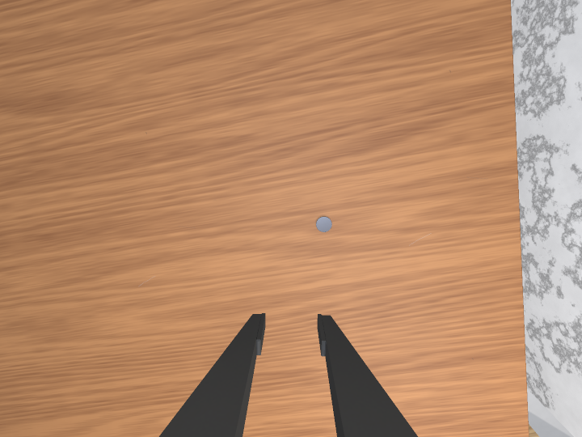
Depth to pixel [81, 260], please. 424 mm
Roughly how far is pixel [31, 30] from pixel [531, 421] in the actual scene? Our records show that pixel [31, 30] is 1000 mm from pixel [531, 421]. 1000 mm
